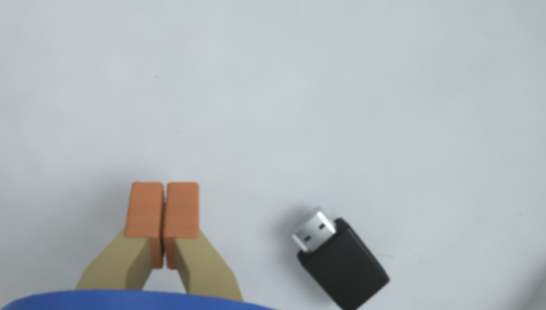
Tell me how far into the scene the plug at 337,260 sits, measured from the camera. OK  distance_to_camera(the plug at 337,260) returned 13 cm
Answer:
13 cm
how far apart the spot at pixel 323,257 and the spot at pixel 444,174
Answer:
6 cm
